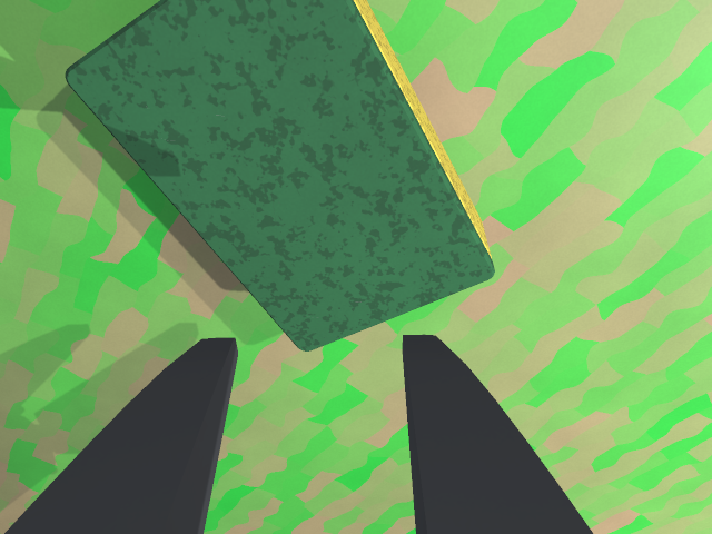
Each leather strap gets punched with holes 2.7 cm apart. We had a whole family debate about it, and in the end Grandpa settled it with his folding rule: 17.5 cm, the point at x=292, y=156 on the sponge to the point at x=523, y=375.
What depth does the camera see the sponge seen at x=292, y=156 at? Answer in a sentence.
That's 17.6 cm.
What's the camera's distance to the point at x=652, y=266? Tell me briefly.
Depth: 23.8 cm.
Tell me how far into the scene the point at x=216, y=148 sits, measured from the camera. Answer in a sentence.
That's 17.5 cm.
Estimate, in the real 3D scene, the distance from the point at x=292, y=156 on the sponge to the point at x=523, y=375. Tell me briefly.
17.5 cm
